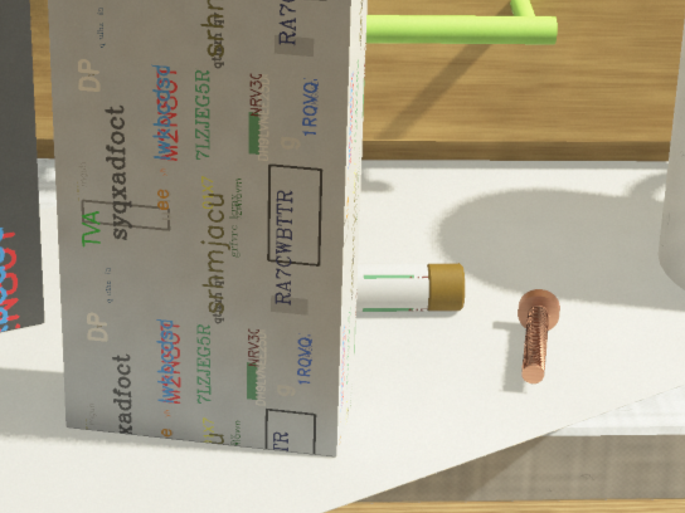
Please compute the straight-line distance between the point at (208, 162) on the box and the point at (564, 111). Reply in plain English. I'd say 265 mm.
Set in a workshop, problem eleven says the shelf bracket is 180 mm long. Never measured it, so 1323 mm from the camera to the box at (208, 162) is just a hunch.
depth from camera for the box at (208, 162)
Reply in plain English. The box at (208, 162) sits about 602 mm away.
